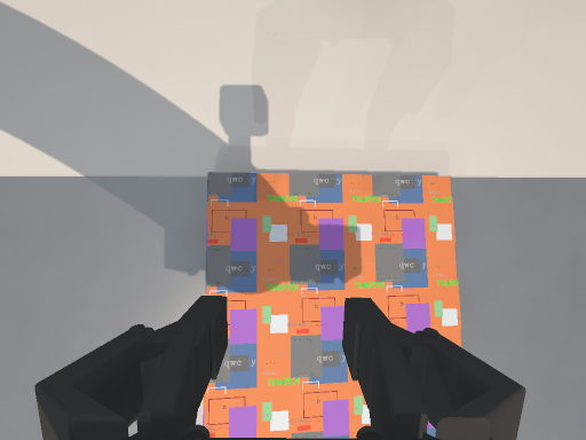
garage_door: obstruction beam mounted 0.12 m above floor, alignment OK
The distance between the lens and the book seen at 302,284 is 0.177 m.
